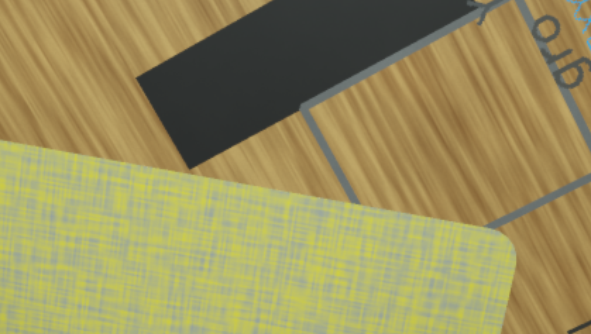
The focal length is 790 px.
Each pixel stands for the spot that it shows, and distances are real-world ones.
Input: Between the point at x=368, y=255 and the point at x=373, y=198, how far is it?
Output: Roughly 2.4 centimetres.
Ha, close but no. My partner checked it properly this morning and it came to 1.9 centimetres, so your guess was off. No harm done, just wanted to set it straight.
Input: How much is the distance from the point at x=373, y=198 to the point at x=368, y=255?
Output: Straight line: 1.9 centimetres.
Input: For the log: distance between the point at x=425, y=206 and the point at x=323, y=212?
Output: 3.2 centimetres
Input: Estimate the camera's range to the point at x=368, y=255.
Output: Depth: 25.2 centimetres.
